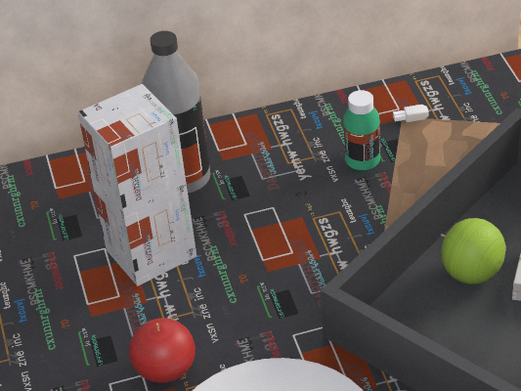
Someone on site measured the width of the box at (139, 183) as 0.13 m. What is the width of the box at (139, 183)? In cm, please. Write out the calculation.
True span = 13.0 cm, as given
Answer: 13.0 cm
